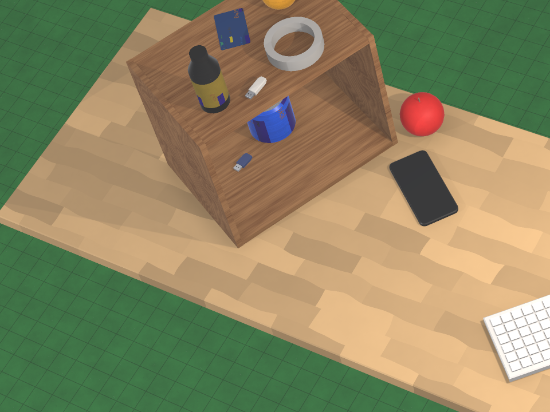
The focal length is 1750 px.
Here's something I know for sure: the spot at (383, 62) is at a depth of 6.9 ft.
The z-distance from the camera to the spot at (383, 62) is 6.9 ft.
